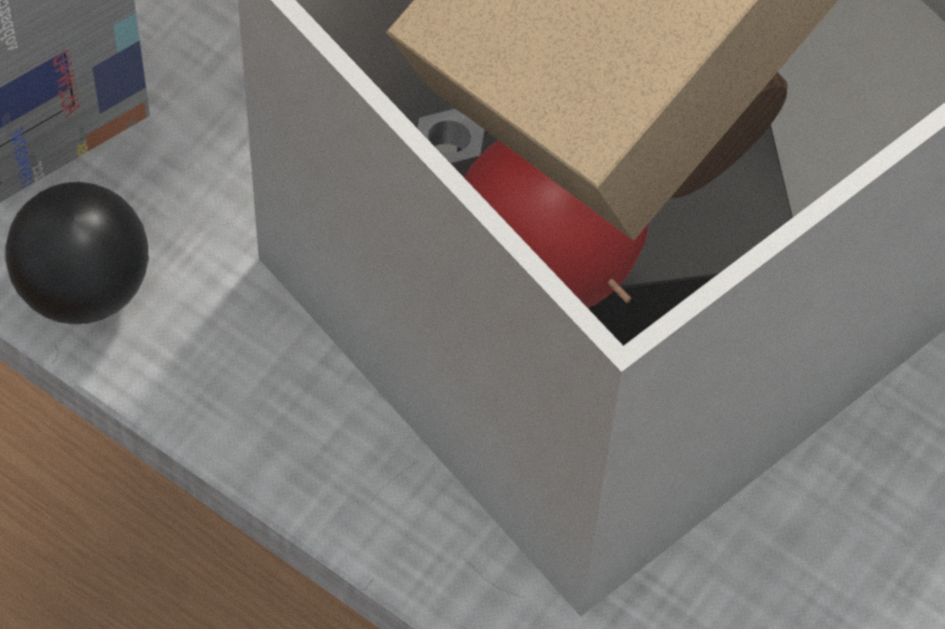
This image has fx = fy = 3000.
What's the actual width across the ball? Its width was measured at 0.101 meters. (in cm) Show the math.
Physical size ~ 10.1 cm (as stated)
Answer: 10.1 cm
